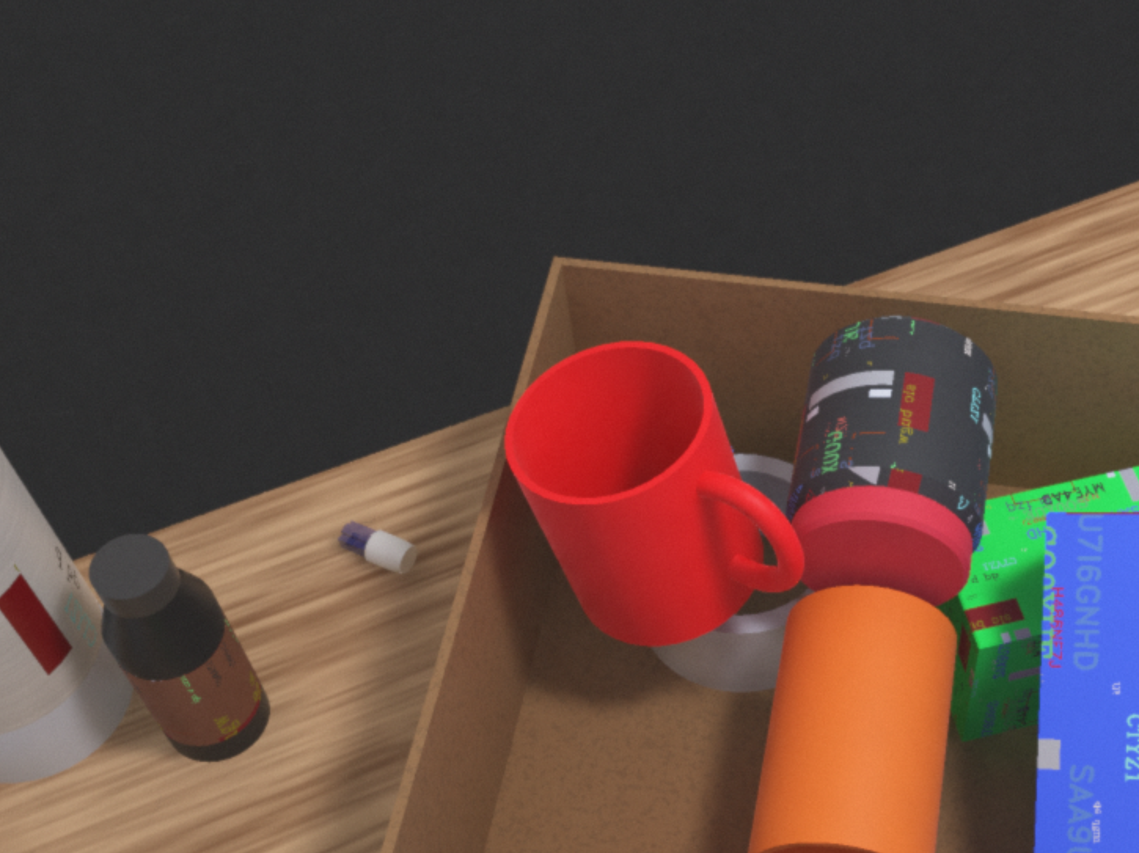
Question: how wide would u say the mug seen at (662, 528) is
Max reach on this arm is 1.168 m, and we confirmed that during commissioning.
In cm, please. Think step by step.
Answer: Depth ≈ 62.2 cm
Edge pixels: (549, 542), (729, 446)
Apparent size = √((729 - 549)² + (542 - 446)²) = 204 px
Focal length ≈ 1680 px
True size = depth × apparent size / focal length = 62.2 × 204 / 1680 = 7.6 cm
